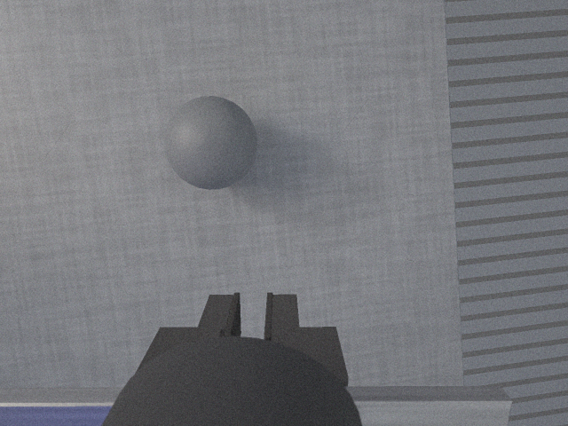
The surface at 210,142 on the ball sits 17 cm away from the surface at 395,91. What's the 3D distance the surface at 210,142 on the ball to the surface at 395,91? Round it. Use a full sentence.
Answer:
Between the surface at 210,142 on the ball and the surface at 395,91, the distance is 17 cm.
